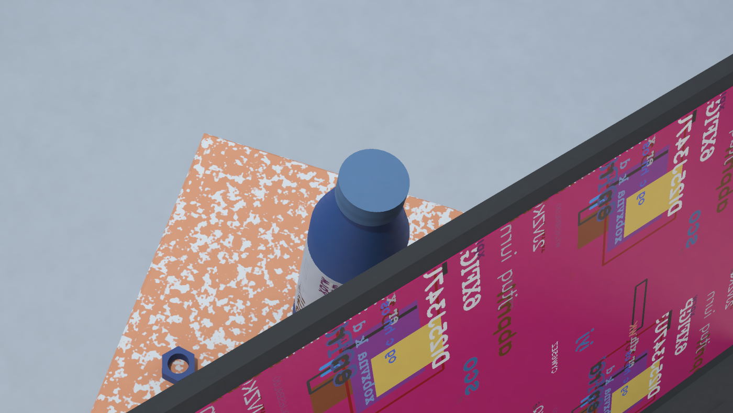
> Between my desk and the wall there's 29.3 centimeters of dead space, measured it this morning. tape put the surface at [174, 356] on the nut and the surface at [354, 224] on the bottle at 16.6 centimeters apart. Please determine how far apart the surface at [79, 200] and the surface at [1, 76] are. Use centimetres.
28.6 centimeters
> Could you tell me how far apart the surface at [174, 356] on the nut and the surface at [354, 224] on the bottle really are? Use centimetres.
16.6 centimeters
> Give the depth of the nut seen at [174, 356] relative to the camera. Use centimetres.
64.9 centimeters
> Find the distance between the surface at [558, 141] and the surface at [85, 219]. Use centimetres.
86 centimeters
